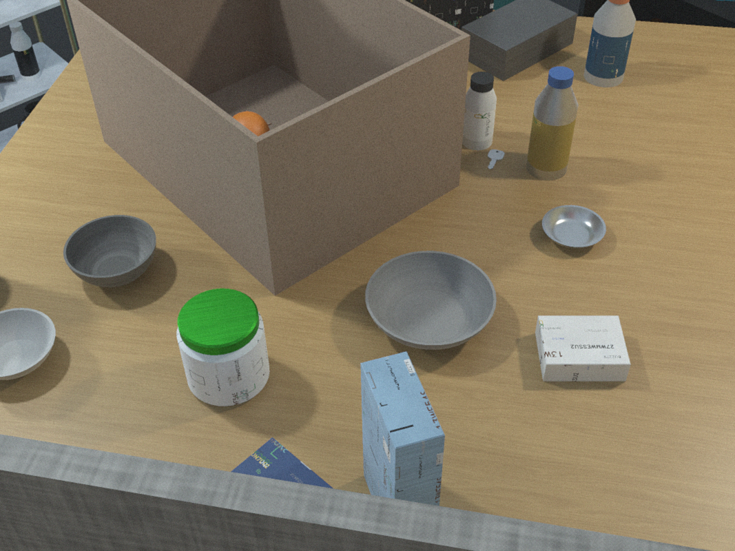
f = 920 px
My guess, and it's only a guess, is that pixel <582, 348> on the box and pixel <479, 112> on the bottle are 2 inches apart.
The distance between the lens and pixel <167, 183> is 46 inches.
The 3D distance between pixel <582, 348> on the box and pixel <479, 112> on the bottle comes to 15 inches.
